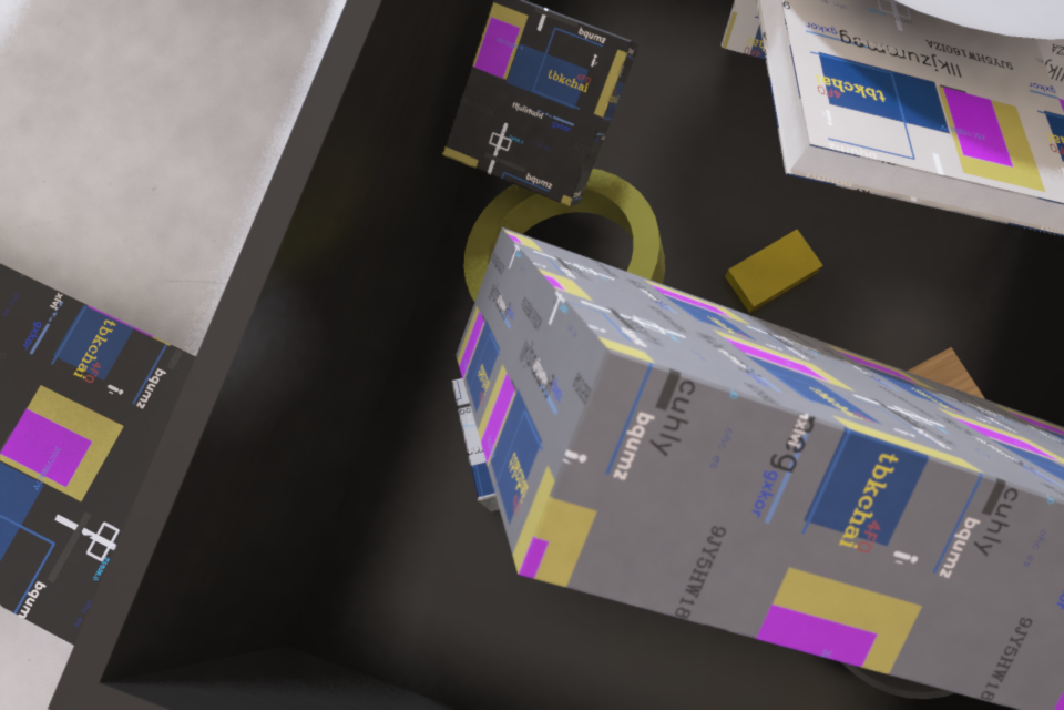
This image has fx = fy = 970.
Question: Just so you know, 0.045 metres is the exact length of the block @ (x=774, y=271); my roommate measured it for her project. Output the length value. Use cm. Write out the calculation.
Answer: Actual span ≈ 4.5 cm (your figure)
There's nothing to calculate: the length is 4.5 cm.
